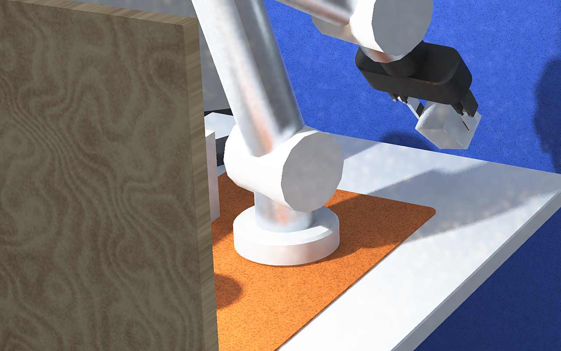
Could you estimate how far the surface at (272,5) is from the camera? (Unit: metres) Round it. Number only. 2.4
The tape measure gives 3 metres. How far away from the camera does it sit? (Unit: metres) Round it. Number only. 3
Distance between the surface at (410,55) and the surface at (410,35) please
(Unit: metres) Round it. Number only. 0.1
